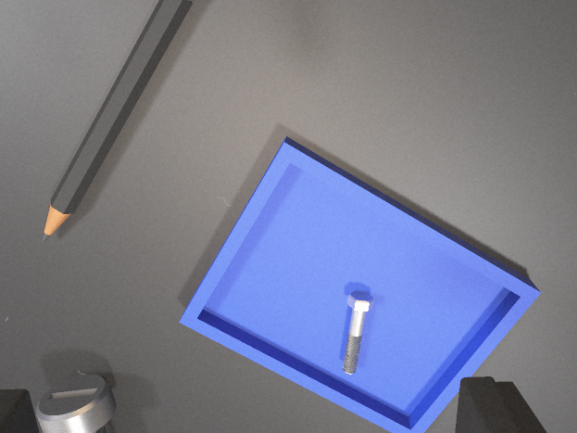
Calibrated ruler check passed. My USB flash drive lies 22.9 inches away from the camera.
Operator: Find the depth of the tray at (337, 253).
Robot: About 8.6 inches
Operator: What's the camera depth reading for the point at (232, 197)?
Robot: About 8.5 inches
